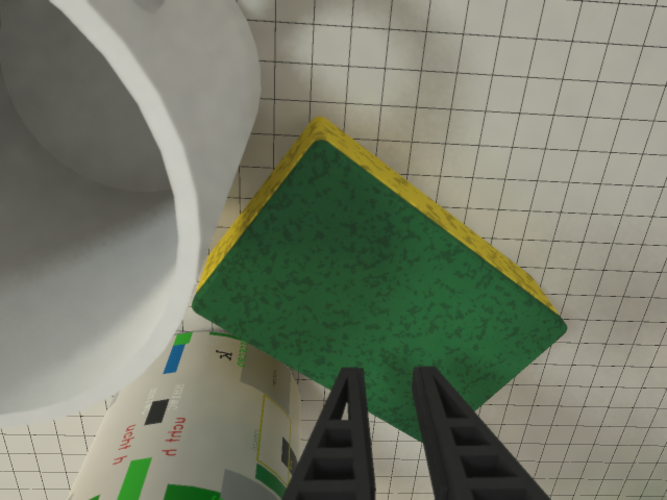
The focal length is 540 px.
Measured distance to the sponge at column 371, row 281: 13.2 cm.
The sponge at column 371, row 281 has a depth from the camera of 13.2 cm.
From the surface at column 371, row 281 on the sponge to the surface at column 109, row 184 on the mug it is 7.3 cm.
